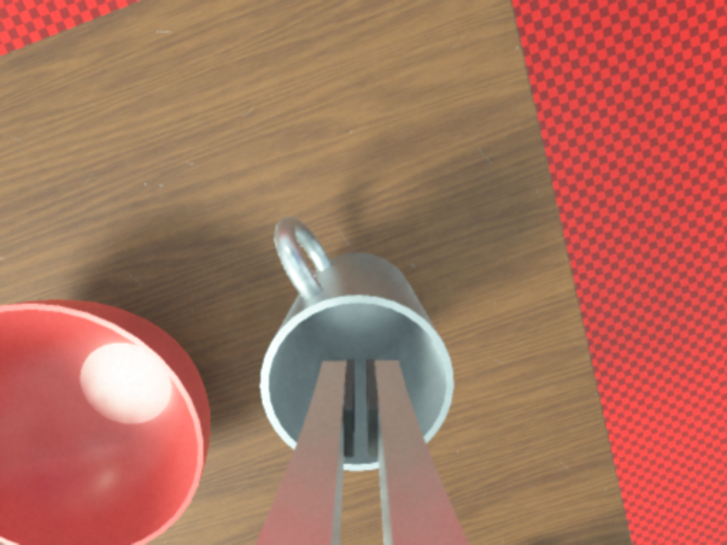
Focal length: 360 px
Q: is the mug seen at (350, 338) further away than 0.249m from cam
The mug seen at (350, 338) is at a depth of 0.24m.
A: no
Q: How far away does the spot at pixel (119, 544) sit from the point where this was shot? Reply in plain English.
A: The distance between the lens and the spot at pixel (119, 544) is 0.206m.
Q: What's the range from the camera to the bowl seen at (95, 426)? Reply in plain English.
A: In camera coordinates, the bowl seen at (95, 426) has a depth of 0.248m.
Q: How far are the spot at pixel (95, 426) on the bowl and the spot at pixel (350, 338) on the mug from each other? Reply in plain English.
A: The segment joining the spot at pixel (95, 426) on the bowl and the spot at pixel (350, 338) on the mug has a length of 0.185m.
